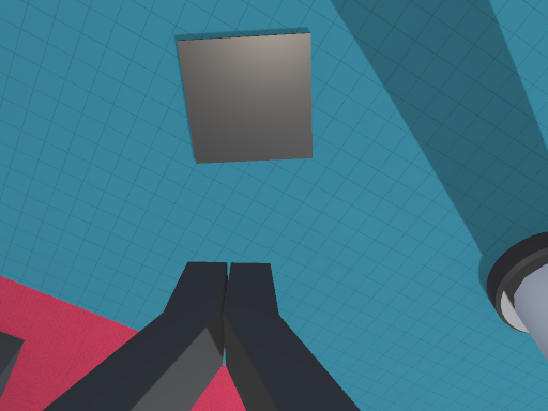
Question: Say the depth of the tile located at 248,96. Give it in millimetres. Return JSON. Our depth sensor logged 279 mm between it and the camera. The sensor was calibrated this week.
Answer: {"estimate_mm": 279}

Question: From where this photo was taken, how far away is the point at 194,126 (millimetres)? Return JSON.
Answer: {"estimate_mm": 289}

